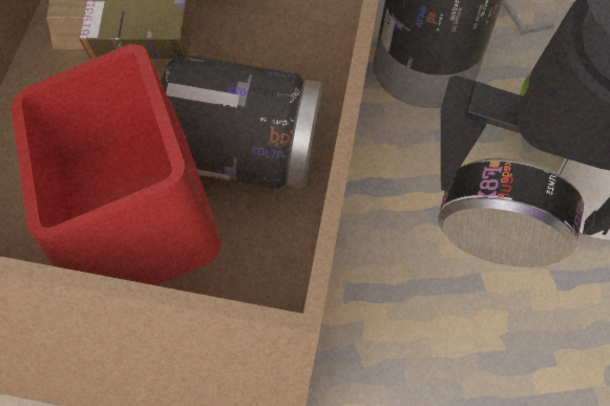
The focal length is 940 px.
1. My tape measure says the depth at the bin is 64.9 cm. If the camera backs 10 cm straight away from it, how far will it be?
74.9 cm
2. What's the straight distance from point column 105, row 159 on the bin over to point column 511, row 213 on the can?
~27.4 cm
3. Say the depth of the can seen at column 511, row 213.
~55.2 cm
